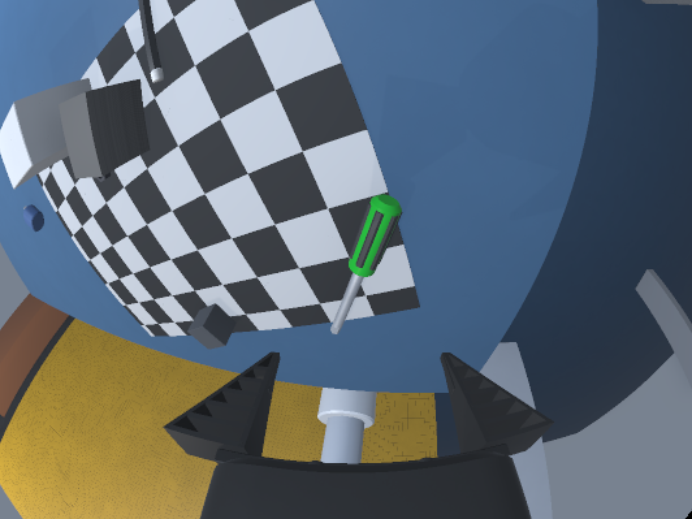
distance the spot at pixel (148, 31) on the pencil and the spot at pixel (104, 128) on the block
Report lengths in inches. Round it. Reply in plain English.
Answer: They're about 3 in apart.
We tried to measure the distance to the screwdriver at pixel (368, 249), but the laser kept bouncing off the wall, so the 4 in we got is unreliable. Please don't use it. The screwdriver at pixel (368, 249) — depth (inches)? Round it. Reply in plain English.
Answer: It's 7 in away.
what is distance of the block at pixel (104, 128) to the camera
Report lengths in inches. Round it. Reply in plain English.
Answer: That's 4 in.
